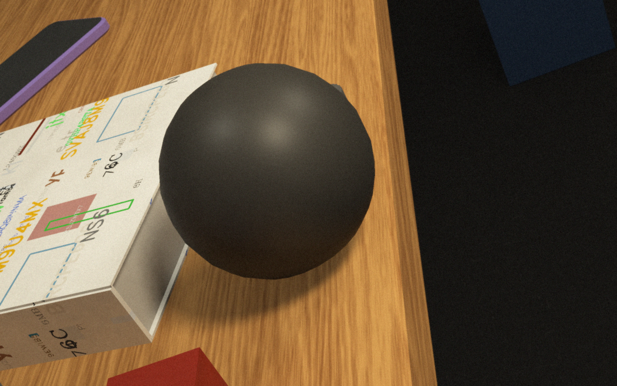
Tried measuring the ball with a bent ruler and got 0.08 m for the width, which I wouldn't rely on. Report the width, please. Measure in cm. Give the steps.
Depth ≈ 26.0 cm
Edge pixels: (170, 219), (362, 123)
Size in the image = sqrt((362 - 170)^2 + (219 - 123)^2) = 215 px
Focal length ≈ 880 px
Physical size = depth * size in the image / focal length = 26.0 * 215 / 880 = 6.4 cm
